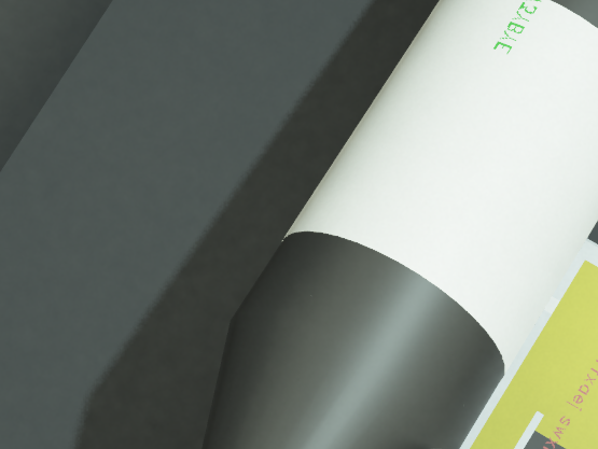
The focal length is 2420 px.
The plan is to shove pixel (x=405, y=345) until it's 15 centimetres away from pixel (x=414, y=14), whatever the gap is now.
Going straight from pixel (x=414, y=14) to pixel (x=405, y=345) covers 17 centimetres.
